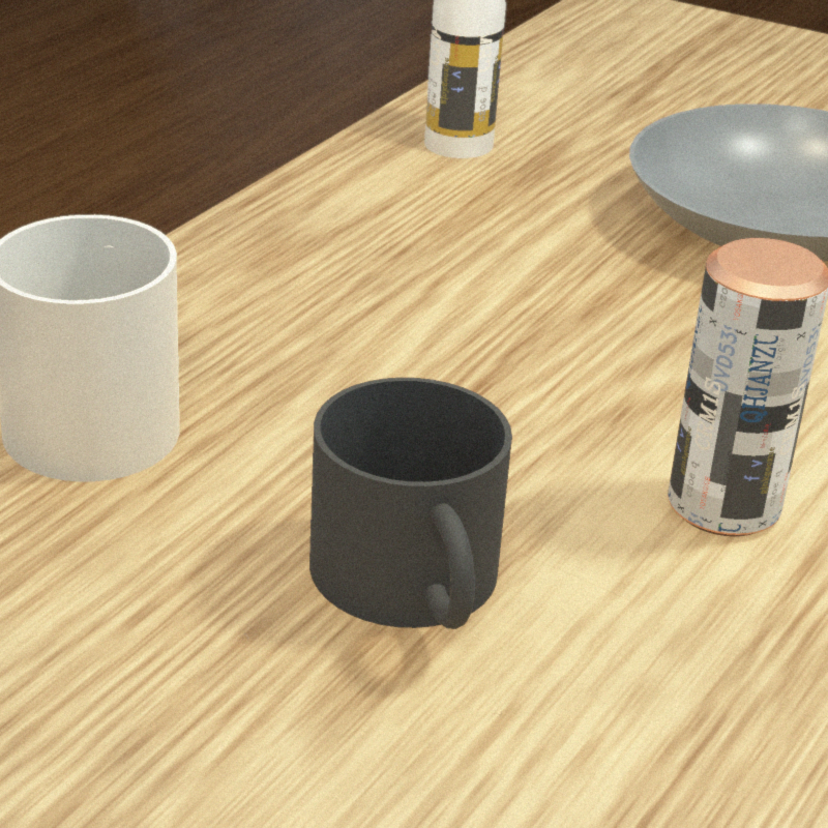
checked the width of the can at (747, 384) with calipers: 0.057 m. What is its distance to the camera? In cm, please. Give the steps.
Actual span = 5.7 cm (from the question)
Endpoints: (688, 374), (805, 399)
Span in pixels = sqrt((805 - 688)^2 + (399 - 374)^2) = 120 px
Focal length ≈ 1750 px
Distance from the camera = focal length * actual span / span in pixels = 1750 * 5.7 / 120 = 83.1 cm
